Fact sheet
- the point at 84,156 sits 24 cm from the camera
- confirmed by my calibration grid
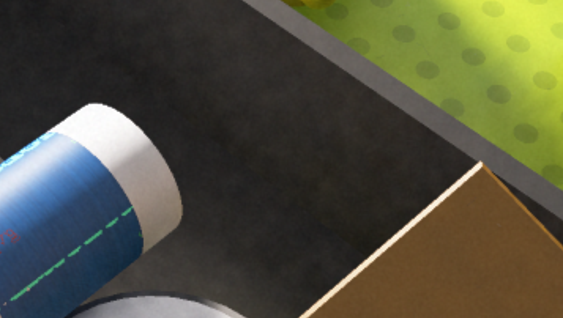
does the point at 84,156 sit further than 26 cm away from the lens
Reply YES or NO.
NO
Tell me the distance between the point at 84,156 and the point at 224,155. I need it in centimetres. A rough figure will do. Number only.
8
